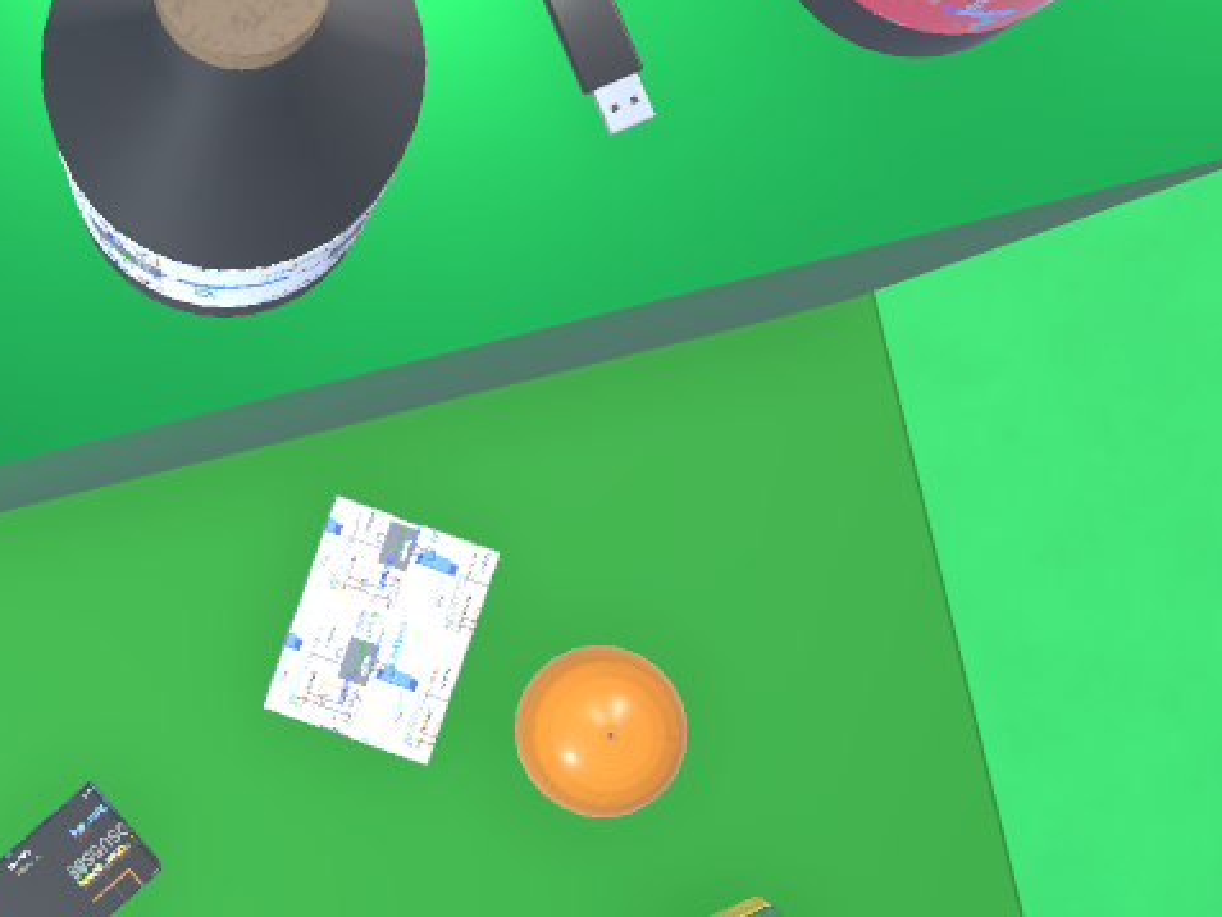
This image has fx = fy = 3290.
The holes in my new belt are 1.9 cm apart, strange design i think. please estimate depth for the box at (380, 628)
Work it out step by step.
Physical size ≈ 7.3 cm
Endpoints: (300, 601), (462, 658)
Apparent size = sqrt((462 - 300)^2 + (658 - 601)^2) = 172 px
Distance = focal length * physical size / apparent size = 3290 * 7.3 / 172 = 139.6 cm
